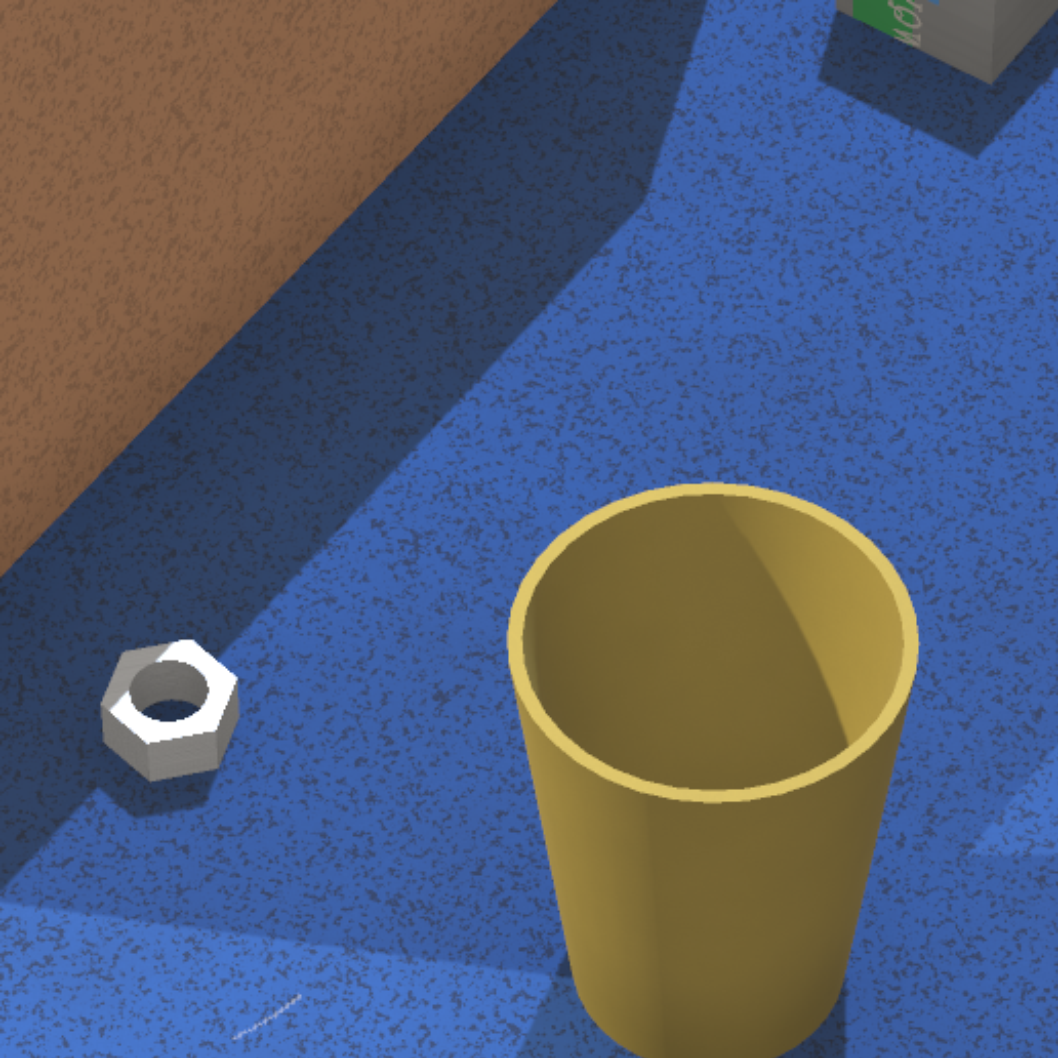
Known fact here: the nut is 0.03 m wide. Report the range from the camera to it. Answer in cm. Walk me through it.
True size: about 3.0 cm (given)
Edge pixels: (103, 722), (236, 698)
Size in pixels = sqrt((236 - 103)^2 + (722 - 698)^2) = 135 px
Focal length: about 7950 px
Distance = focal length * true size / size in pixels = 7950 * 3.0 / 135 = 176.7 cm
